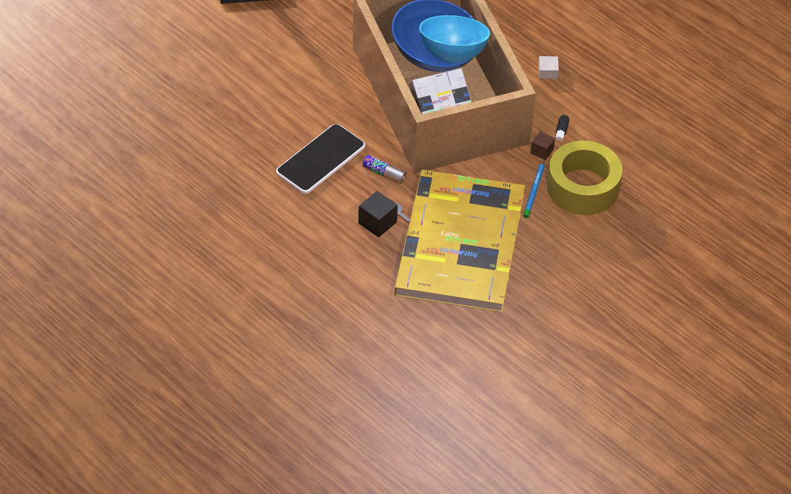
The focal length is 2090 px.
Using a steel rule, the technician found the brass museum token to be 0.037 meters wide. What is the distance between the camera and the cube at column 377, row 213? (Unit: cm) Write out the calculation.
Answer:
Physical size ~ 6.1 cm
Edges: (362, 203), (393, 225)
Apparent size = sqrt((393 - 362)**2 + (225 - 203)**2) = 38 px
Distance = focal length * physical size / apparent size = 2090 * 6.1 / 38 = 335.5 cm
